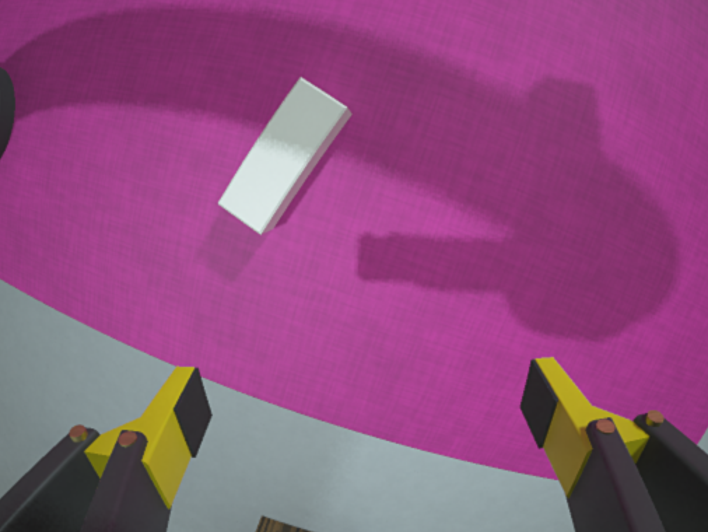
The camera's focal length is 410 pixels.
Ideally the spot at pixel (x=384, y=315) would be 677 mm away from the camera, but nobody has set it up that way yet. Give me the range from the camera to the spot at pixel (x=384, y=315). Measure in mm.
238
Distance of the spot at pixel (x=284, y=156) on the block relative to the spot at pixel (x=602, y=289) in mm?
200
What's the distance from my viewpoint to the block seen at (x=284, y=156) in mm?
199
